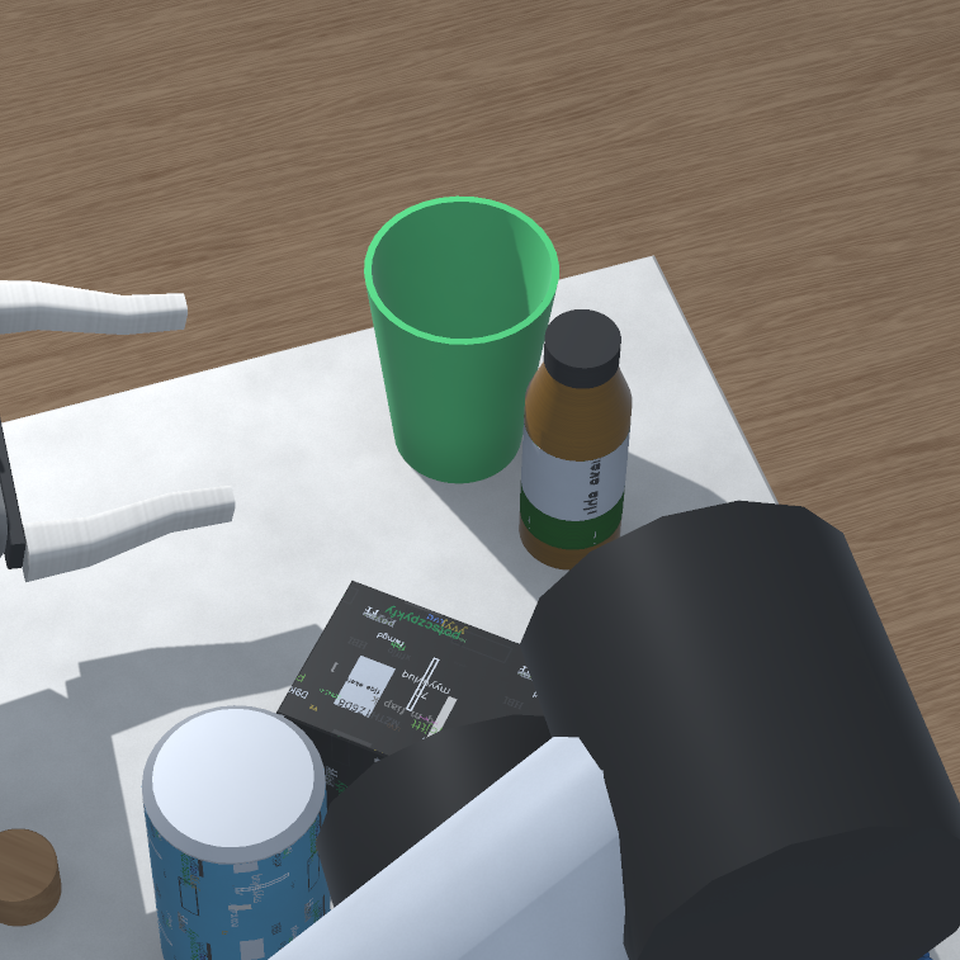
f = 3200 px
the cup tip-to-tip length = 12.2 centimetres.
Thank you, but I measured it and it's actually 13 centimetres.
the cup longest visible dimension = 13 centimetres.
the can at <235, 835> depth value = 120.1 centimetres.
